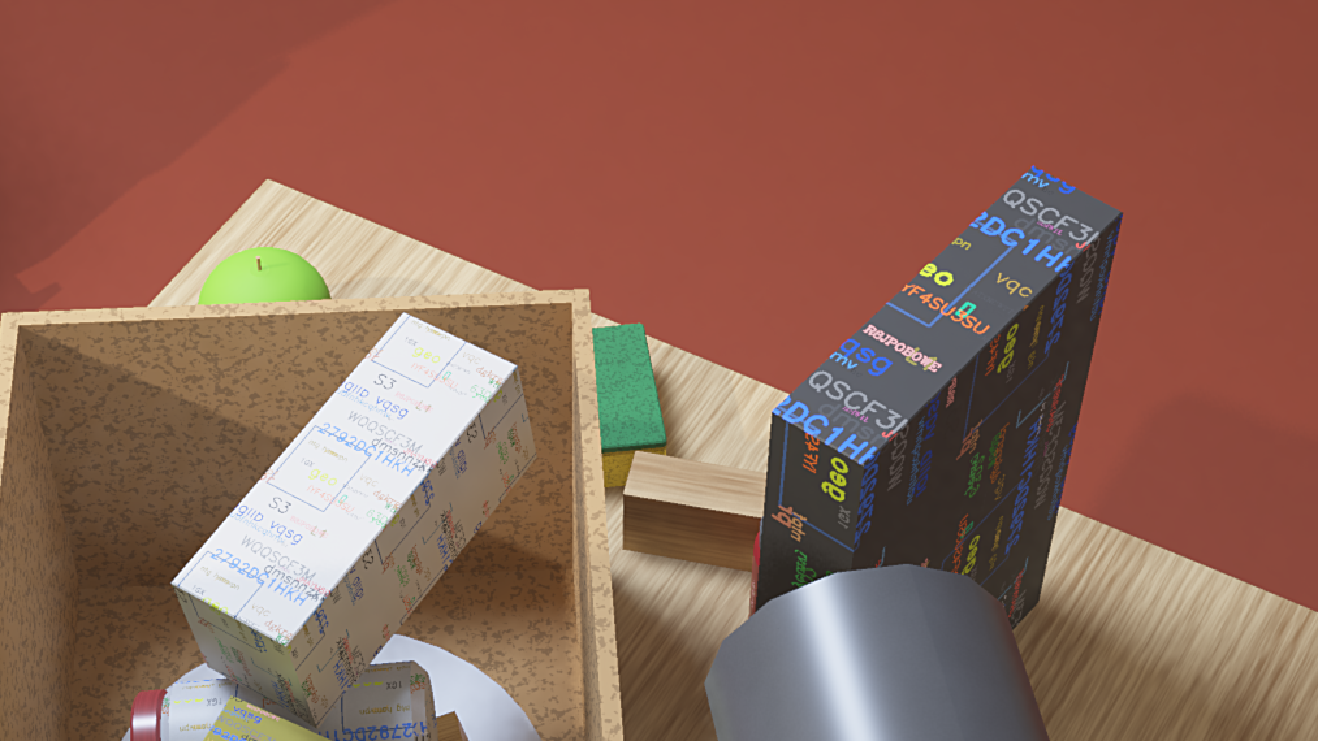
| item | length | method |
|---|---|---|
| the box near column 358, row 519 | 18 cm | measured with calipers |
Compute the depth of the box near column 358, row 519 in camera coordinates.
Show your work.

True size = 18.0 cm (as stated)
Opposite edges: (226, 678), (489, 354)
Size in the image = √((489 - 226)² + (678 - 354)²) = 417 px
Focal length ≈ 2670 px
Distance from the camera = focal length · true size / size in the image = 2670 · 18.0 / 417 = 115.3 cm
